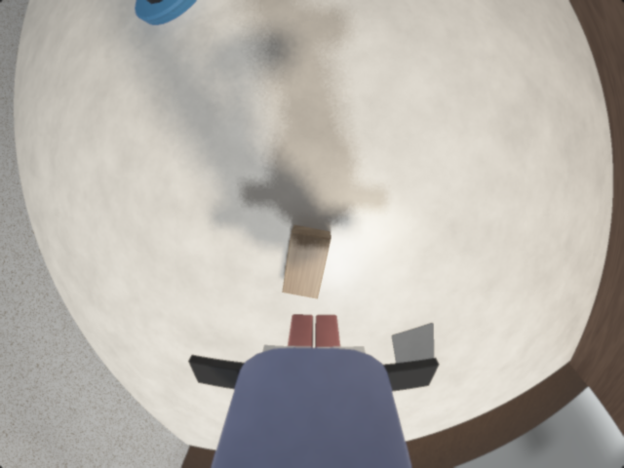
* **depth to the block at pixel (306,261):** 21 centimetres
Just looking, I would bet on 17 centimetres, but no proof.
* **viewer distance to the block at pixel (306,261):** 21 centimetres
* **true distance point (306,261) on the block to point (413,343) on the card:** 18 centimetres
